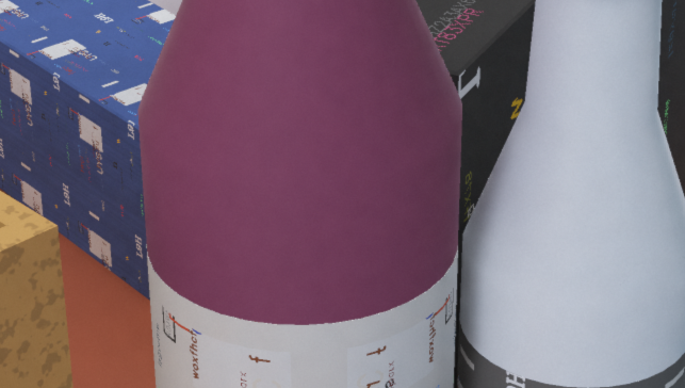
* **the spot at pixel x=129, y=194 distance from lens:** 27 inches
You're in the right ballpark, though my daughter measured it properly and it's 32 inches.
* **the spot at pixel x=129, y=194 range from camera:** 32 inches
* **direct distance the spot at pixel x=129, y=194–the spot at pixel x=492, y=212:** 12 inches
